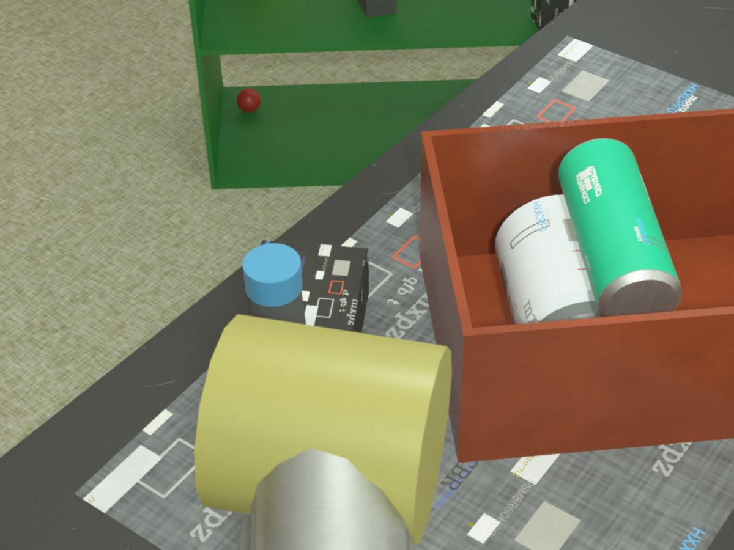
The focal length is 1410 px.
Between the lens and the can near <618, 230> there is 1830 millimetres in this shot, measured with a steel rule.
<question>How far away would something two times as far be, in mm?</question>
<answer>3660 millimetres.</answer>
